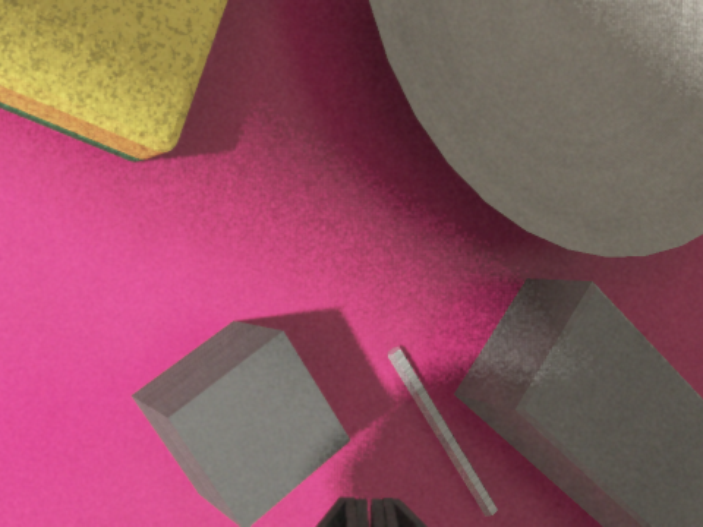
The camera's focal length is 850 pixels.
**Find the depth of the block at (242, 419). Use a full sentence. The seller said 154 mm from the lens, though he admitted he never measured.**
The distance from the camera to the block at (242, 419) is 173 mm.

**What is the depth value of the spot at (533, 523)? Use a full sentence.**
Along the camera's viewing axis, the spot at (533, 523) is 248 mm out.

